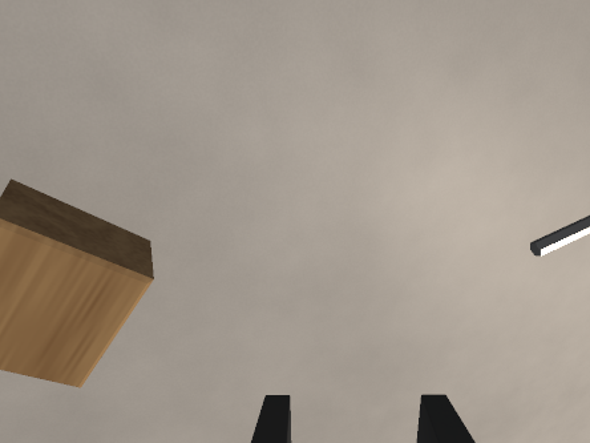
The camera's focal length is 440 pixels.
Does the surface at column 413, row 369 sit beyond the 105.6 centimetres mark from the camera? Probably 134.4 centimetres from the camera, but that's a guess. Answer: no
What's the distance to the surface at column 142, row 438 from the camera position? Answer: 20.4 centimetres
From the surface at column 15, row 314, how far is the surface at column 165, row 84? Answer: 8.1 centimetres
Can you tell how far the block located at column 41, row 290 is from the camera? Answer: 12.8 centimetres
